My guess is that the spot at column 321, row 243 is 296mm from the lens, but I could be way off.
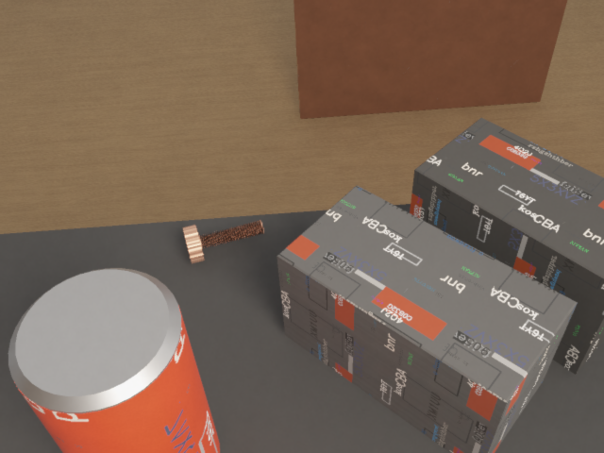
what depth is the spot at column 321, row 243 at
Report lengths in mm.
341

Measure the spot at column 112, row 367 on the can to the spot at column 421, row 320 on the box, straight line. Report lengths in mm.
141

